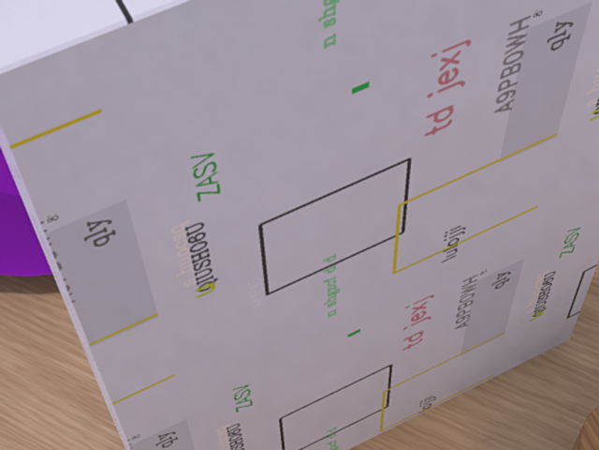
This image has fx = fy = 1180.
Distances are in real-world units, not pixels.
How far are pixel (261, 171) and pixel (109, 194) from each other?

Somewhere around 4.3 cm.

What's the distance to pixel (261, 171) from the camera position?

Looks like 30.7 cm.

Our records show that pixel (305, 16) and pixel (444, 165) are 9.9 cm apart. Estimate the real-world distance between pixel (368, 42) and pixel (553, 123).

I get 10 cm.

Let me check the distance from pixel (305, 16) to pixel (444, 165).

Straight line: 9.9 cm.

